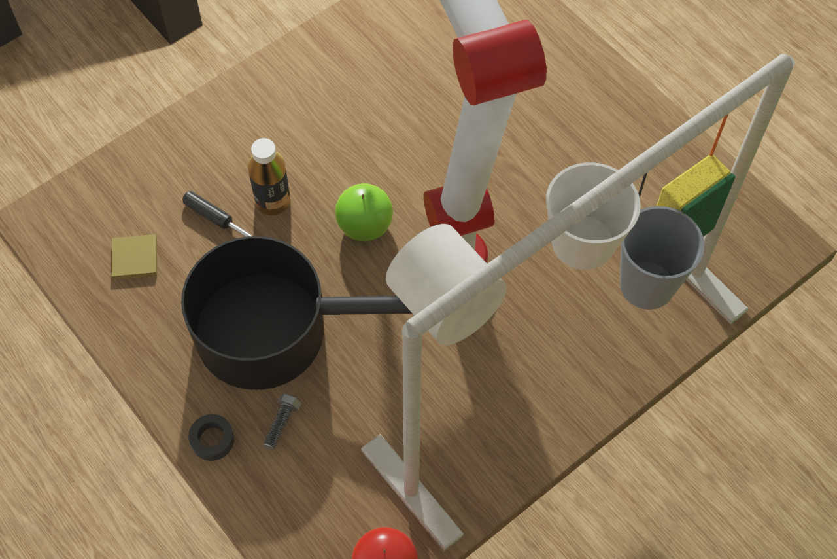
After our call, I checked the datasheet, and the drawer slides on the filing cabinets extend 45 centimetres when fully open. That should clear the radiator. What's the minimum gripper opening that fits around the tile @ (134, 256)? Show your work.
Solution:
Depth ≈ 166.2 cm
Edges: (111, 258), (156, 254)
Span in the image = sqrt((156 - 111)^2 + (258 - 254)^2) = 45 px
Focal length ≈ 1270 px
True span = depth * span in the image / focal length = 166.2 * 45 / 1270 = 5.9 cm
